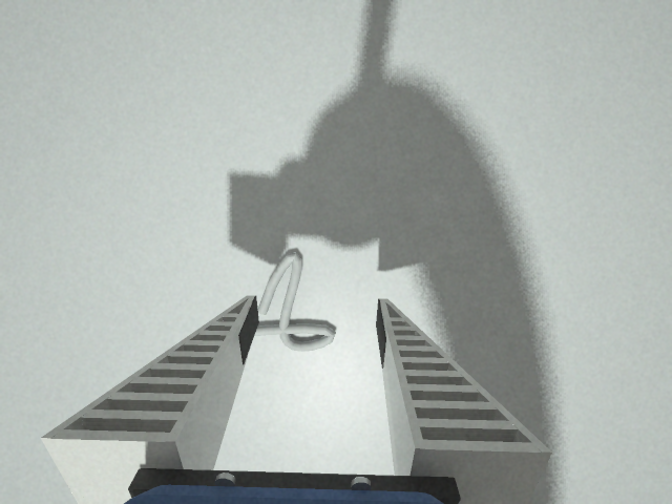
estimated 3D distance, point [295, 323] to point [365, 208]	8.4 centimeters.
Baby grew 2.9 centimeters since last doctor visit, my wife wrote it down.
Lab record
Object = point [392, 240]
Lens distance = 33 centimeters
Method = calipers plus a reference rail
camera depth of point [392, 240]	33 centimeters.
